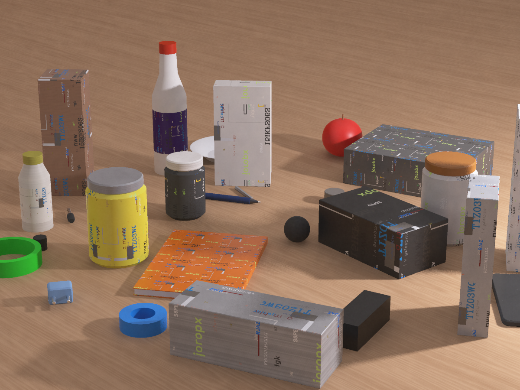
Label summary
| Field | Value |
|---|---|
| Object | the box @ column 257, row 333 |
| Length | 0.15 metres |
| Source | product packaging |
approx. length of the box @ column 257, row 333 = 0.15 metres
